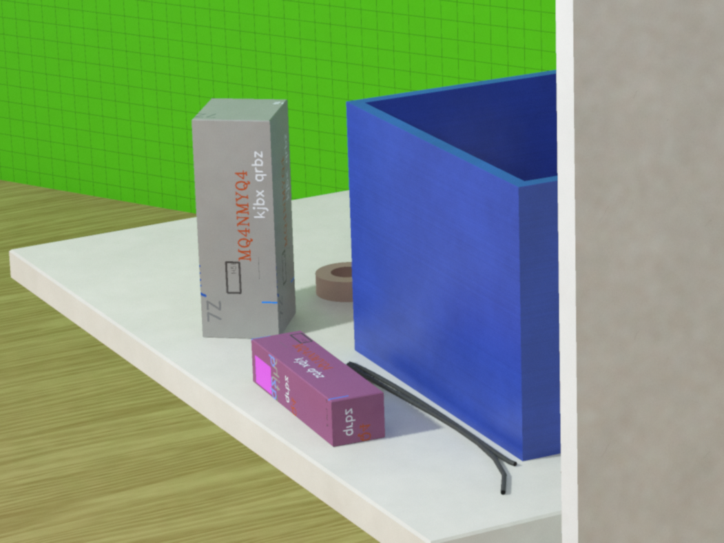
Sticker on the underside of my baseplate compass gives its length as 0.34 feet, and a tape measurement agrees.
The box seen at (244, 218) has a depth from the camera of 8 feet.
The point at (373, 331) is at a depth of 8 feet.
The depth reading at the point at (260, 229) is 8 feet.
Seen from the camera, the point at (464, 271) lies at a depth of 8 feet.
